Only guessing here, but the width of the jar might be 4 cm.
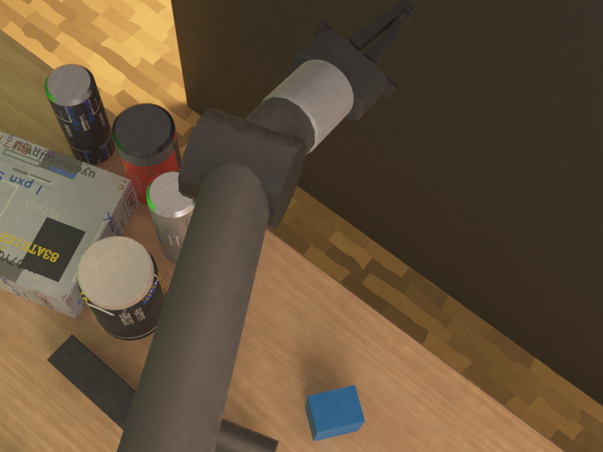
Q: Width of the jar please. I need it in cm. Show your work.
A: Depth ≈ 75.2 cm
Endpoints: (85, 301), (160, 275)
Apparent size = √((160 - 85)² + (301 - 275)²) = 79 px
Focal length ≈ 770 px
Physical size = depth · apparent size / focal length = 75.2 · 79 / 770 = 7.7 cm
